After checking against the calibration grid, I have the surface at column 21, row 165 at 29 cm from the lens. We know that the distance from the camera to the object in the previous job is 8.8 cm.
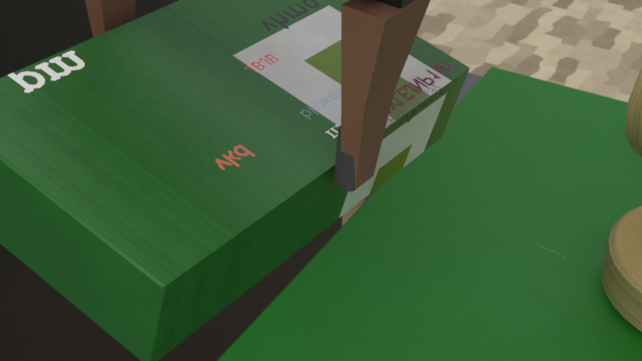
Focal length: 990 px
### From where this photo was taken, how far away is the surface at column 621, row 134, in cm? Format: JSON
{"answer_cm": 85.2}

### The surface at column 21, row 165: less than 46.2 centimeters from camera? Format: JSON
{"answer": true}

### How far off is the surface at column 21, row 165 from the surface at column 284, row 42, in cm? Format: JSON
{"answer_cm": 11.8}

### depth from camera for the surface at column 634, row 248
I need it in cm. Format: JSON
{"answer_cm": 66}

